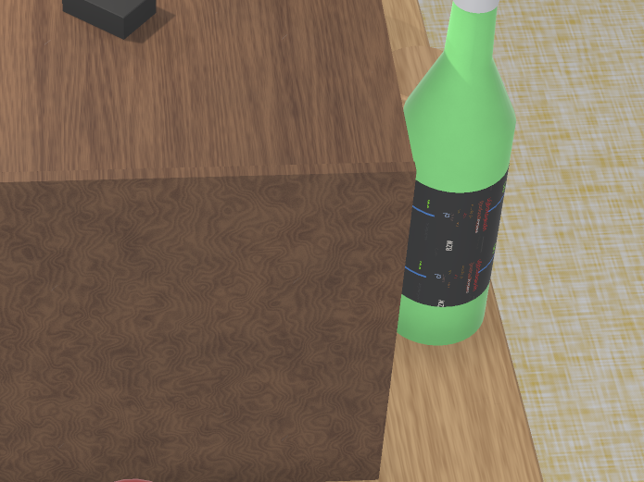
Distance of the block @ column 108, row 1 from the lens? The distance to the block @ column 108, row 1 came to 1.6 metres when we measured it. Using the given value, 1.6 metres.
